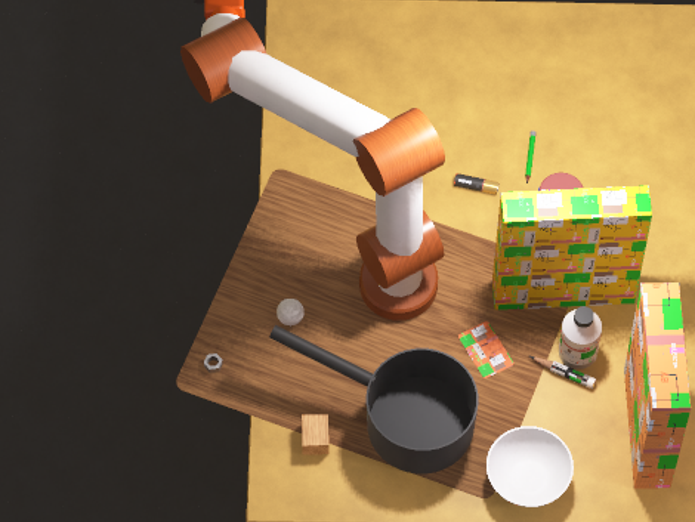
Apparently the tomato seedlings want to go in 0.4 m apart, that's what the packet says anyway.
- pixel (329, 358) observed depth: 4.4 m.
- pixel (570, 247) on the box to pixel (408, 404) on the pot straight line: 0.4 m.
